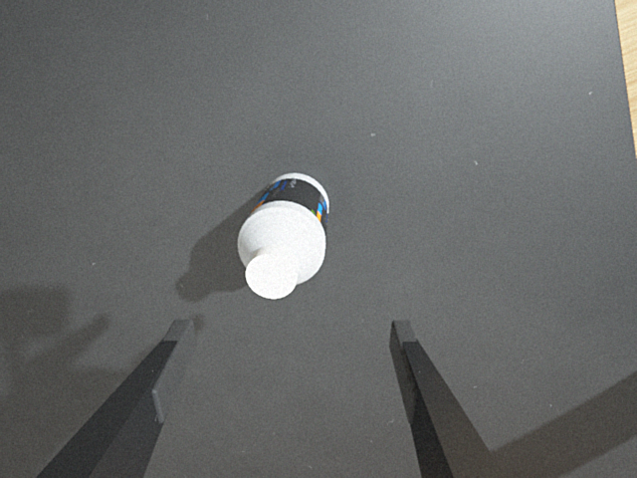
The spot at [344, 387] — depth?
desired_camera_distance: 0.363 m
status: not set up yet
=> Roughly 0.422 m from the viewpoint.
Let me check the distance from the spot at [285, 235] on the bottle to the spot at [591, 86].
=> Straight line: 0.258 m.
